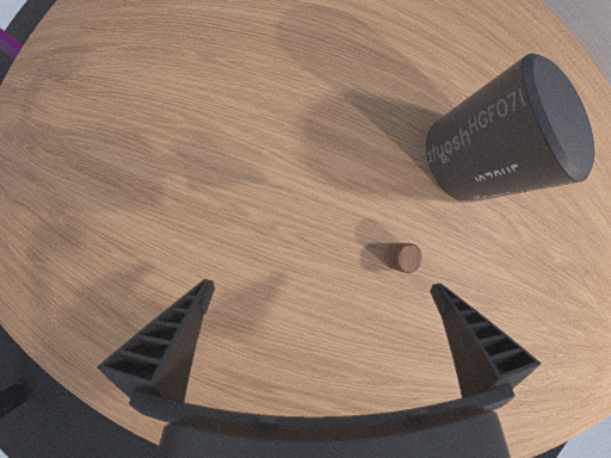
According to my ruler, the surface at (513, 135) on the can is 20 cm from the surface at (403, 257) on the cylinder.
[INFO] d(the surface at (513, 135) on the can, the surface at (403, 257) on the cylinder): 20 cm.
